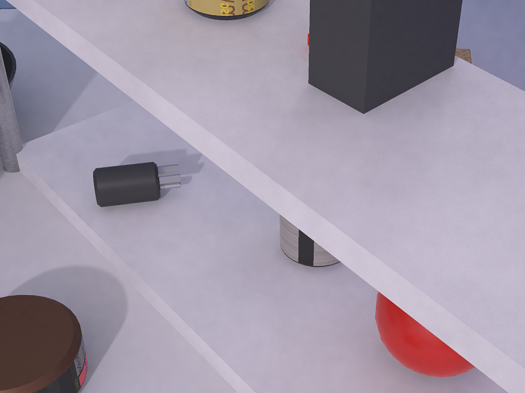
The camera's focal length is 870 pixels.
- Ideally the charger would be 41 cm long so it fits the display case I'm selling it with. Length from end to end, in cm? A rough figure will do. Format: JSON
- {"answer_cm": 6}
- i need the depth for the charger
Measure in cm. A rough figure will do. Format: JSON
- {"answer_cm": 64}
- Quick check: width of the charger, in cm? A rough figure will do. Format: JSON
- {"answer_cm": 3}
